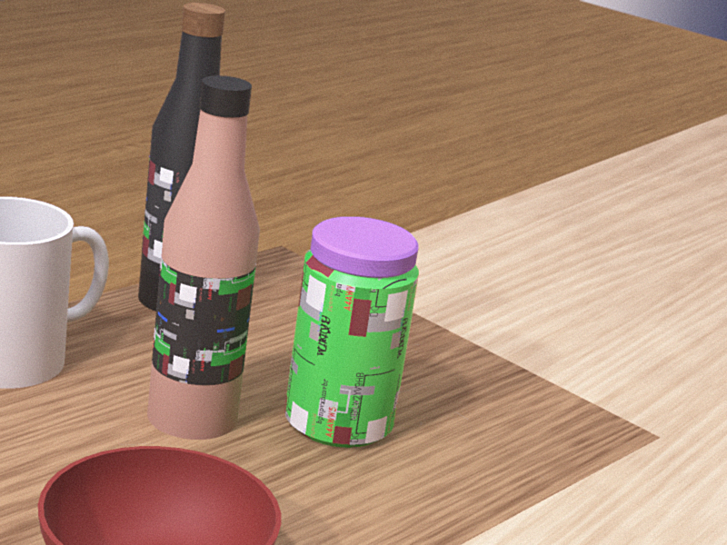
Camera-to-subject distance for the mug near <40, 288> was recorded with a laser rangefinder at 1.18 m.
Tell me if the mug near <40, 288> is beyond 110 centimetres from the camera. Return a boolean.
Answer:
true
